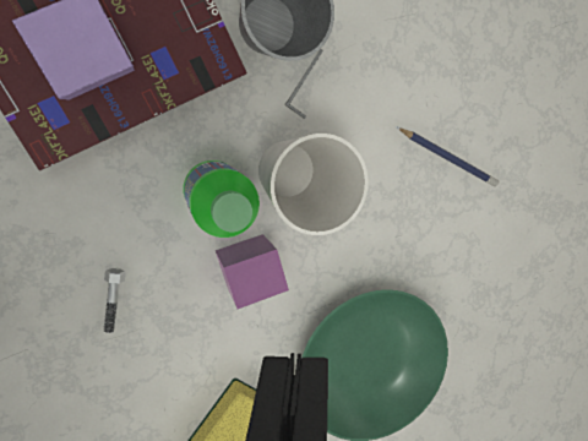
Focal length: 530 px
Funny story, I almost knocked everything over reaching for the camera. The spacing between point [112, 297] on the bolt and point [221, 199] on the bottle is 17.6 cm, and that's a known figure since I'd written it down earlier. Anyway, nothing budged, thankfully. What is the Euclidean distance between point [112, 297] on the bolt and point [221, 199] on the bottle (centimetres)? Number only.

17.6

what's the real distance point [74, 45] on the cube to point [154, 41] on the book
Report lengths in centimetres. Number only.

8.3

